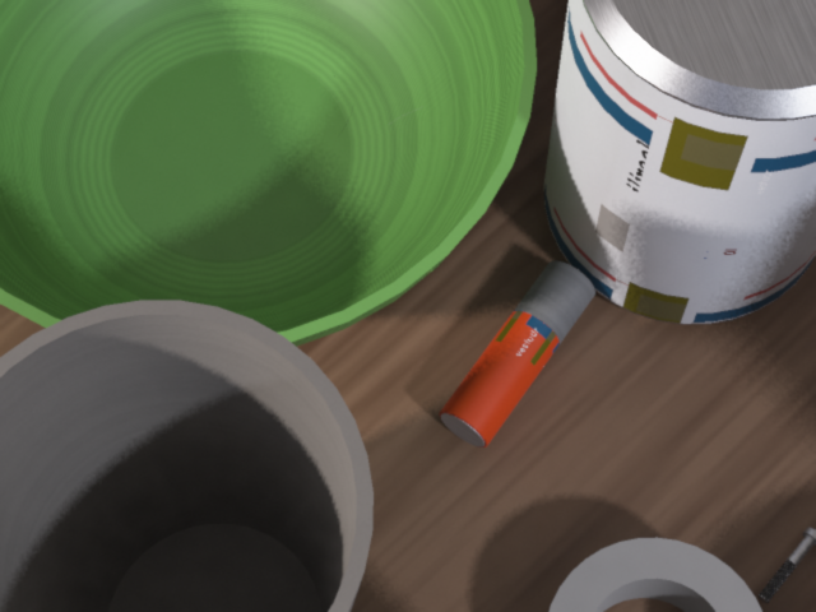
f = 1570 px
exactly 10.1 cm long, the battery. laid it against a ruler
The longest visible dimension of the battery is 10.1 cm.
